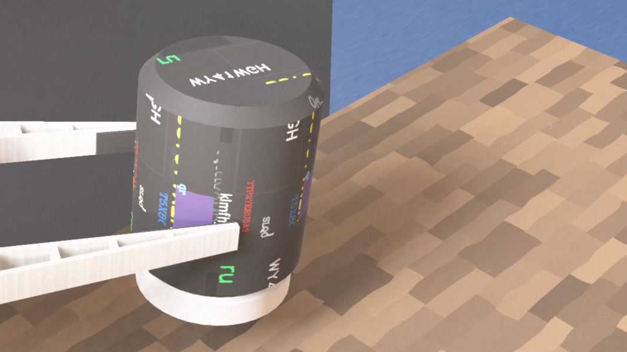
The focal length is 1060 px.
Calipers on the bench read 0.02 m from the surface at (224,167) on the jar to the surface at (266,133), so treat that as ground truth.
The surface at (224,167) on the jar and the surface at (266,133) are 0.02 m apart.
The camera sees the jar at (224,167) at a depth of 0.38 m.
